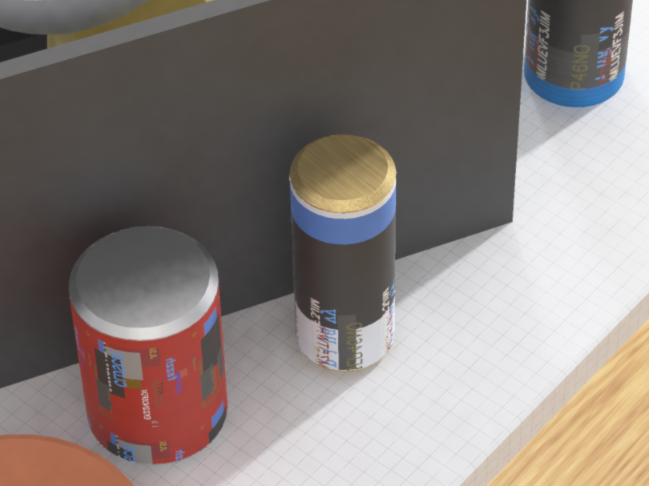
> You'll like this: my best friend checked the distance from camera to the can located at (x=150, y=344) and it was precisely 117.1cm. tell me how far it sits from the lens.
It's 117.1cm, as stated.
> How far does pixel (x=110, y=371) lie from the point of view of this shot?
The camera is 119.3cm from pixel (x=110, y=371).
